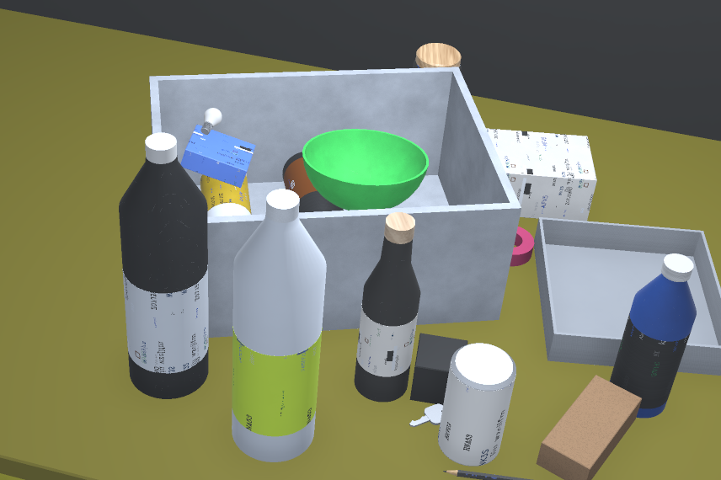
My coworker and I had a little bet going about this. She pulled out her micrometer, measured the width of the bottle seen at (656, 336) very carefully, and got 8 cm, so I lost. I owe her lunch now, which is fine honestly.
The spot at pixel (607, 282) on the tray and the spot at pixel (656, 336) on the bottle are 31 cm apart.
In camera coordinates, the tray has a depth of 185 cm.
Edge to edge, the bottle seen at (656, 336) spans 8 cm.
